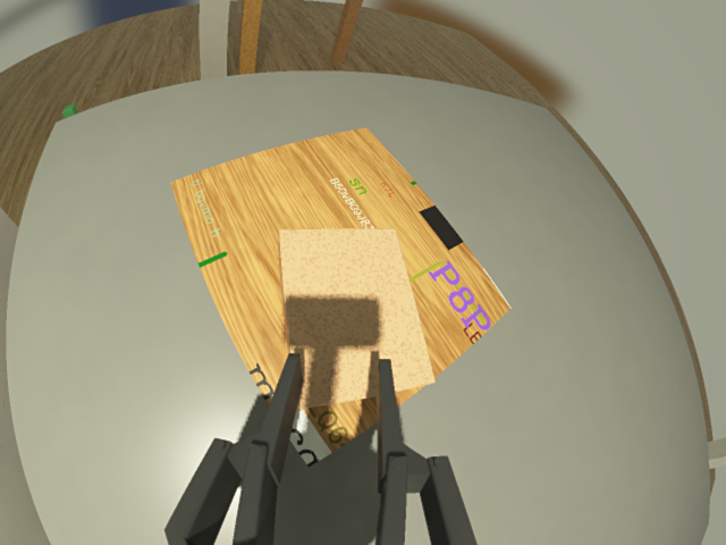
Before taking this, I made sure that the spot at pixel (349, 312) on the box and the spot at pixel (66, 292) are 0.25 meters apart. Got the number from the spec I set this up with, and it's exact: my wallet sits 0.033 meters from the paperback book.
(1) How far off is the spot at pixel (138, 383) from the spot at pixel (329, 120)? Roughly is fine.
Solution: 0.34 meters
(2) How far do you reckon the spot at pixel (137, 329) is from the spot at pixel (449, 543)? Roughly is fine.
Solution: 0.23 meters
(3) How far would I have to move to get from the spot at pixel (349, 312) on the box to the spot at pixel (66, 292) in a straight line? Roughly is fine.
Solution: 0.25 meters
